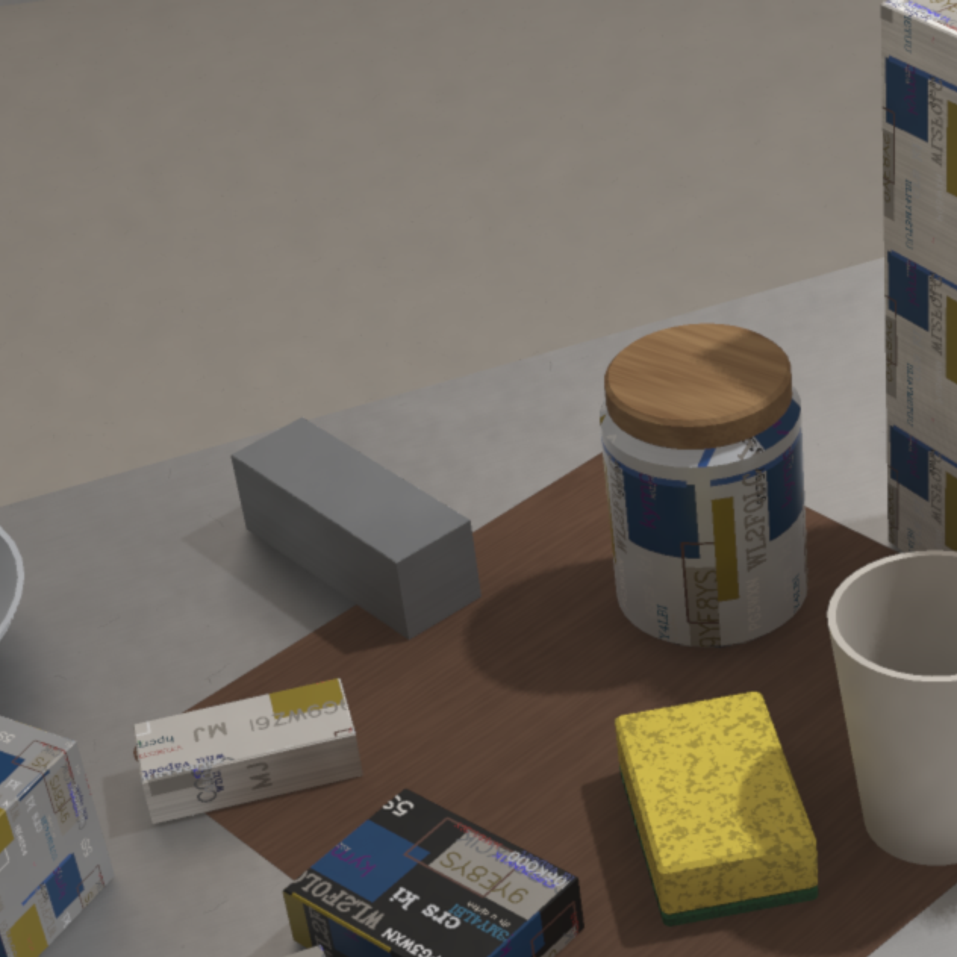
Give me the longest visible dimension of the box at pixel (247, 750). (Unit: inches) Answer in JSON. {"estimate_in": 3.5}
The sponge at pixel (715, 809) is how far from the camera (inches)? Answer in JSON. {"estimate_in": 37.2}
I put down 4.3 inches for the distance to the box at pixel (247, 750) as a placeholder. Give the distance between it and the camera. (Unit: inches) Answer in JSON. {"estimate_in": 39.9}
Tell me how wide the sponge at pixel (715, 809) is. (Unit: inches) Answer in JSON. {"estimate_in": 2.5}
